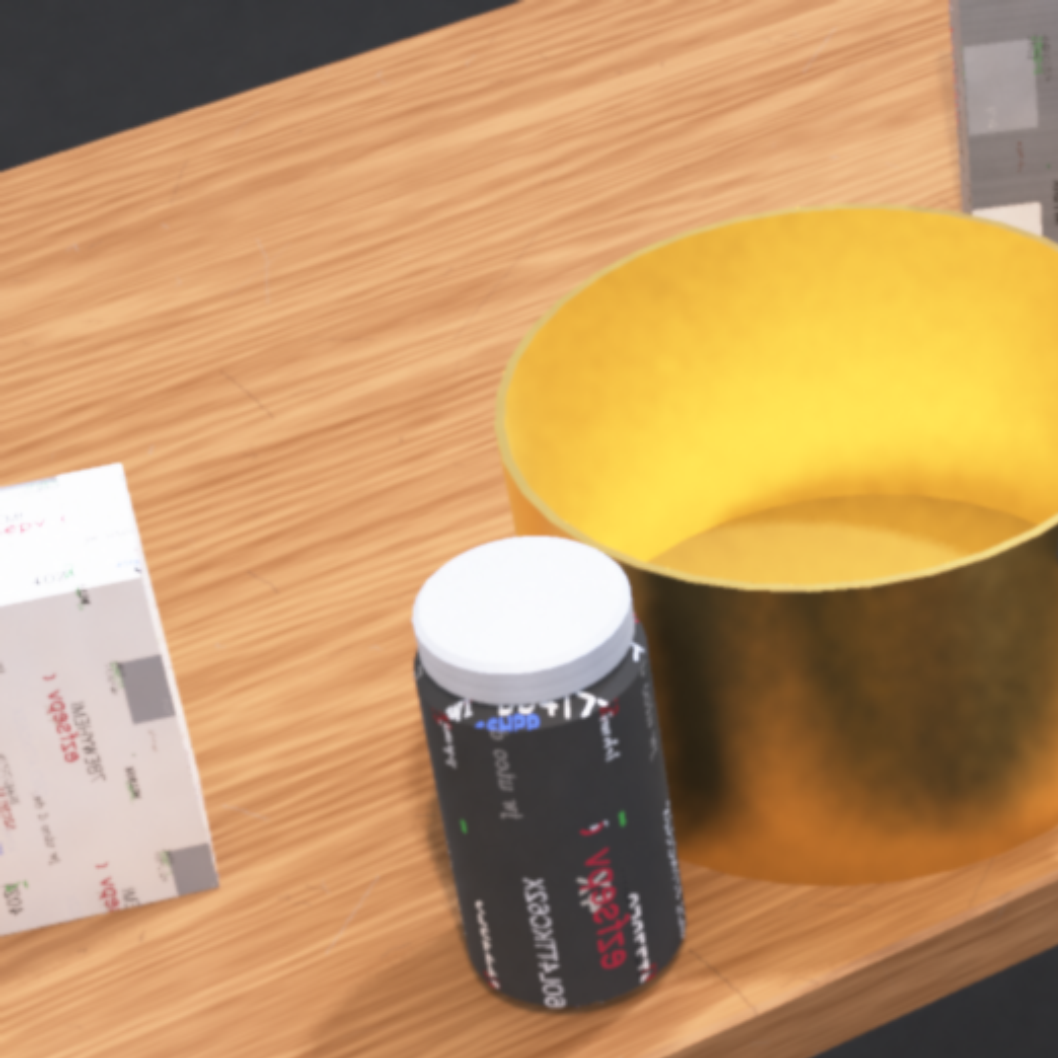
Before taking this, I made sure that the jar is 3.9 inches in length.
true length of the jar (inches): 3.9
